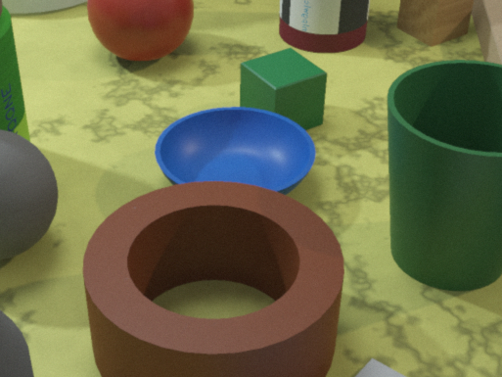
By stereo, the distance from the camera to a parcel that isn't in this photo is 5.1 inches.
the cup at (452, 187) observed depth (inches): 15.7
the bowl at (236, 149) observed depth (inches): 21
